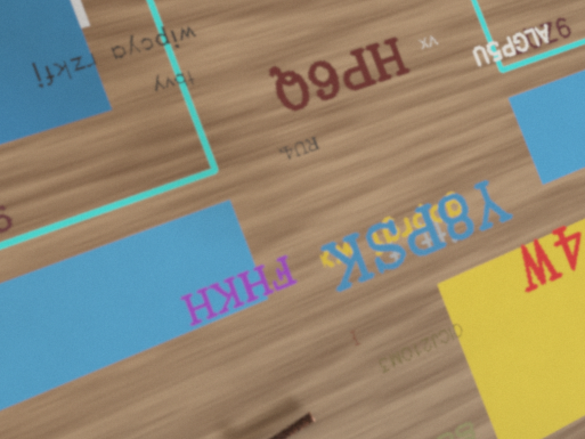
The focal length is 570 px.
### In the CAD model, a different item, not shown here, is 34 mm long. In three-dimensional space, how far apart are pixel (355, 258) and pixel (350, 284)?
Approximately 7 mm

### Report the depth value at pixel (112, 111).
Approximately 143 mm

